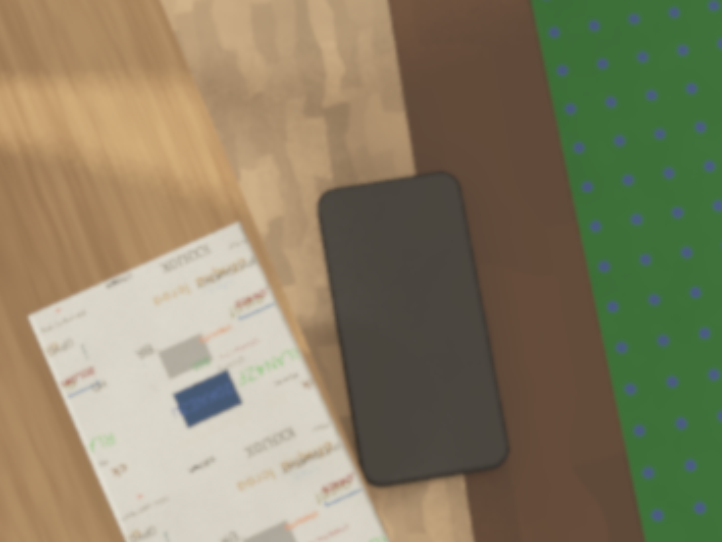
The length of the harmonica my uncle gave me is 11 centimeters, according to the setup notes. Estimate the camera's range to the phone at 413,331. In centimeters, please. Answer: 95.7 centimetres
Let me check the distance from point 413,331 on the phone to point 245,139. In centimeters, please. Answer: 13.6 centimetres
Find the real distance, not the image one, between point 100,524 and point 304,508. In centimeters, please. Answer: 18.2 centimetres
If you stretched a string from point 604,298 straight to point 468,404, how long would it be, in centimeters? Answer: 75.2 centimetres
